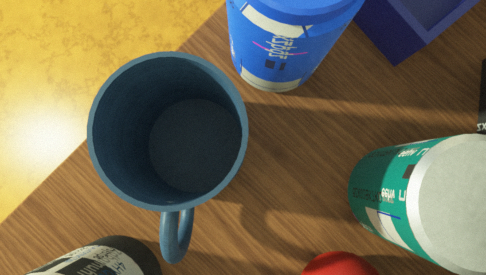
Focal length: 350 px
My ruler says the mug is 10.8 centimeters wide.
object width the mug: 10.8 centimeters
